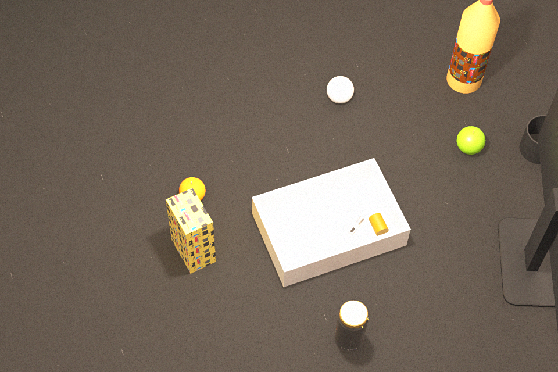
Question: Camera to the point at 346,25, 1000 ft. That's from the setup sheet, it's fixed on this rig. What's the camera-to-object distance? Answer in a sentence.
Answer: About 8.9 ft, going by the photo. Is 1000 ft a typo?

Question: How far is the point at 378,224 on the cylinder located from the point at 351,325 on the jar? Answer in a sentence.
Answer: I get 1 ft.

